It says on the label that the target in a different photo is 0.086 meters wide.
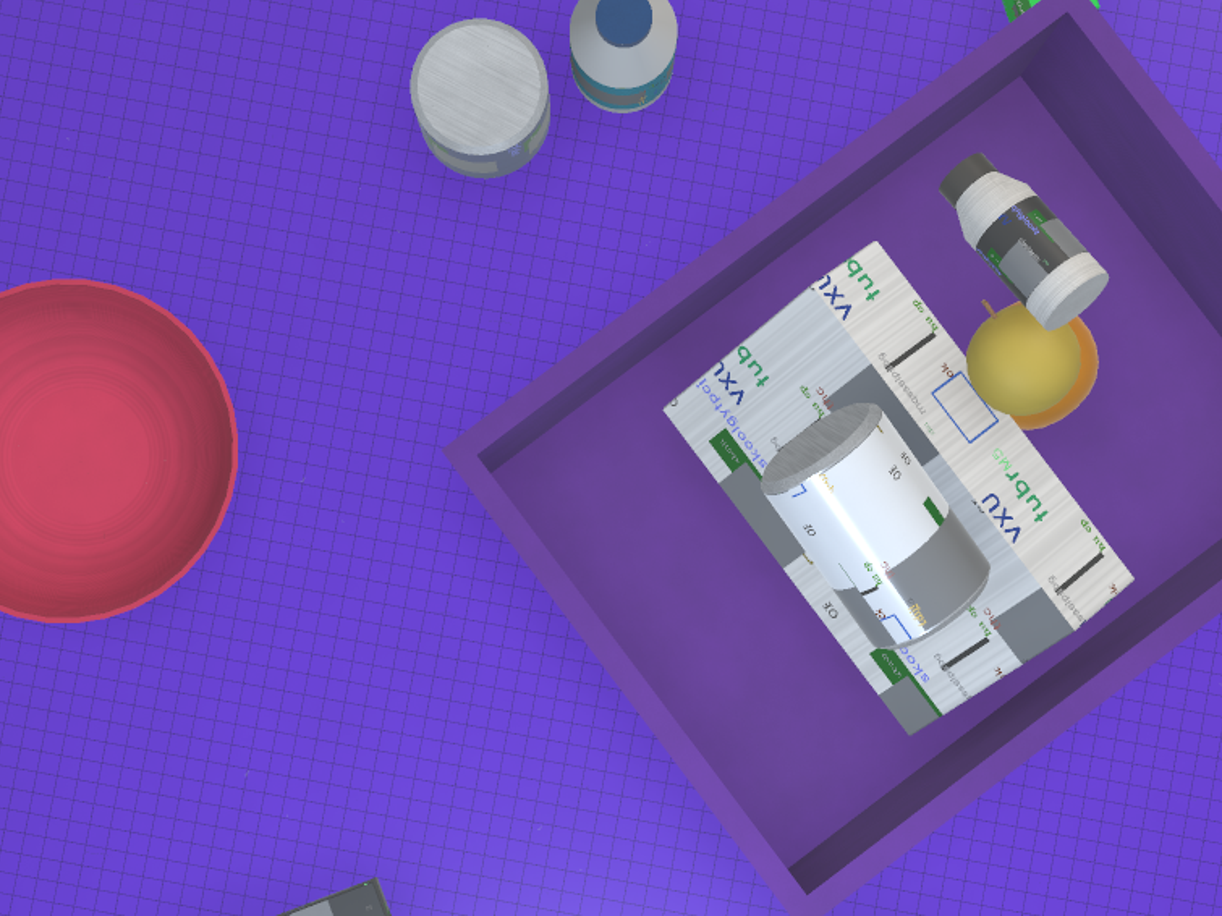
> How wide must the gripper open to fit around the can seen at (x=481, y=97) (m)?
0.07 meters
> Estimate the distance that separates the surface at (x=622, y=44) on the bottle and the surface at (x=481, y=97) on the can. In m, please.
0.09 meters
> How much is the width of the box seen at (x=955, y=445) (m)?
0.22 meters
